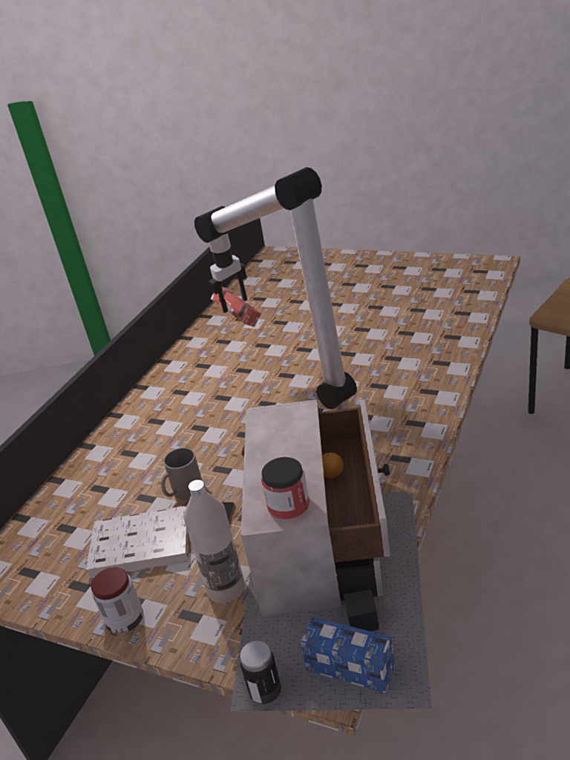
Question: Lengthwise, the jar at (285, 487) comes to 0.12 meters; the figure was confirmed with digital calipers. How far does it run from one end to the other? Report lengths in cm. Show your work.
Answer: Real size = 12.0 cm (given)
No estimate is needed, so the answer is 12.0 cm.
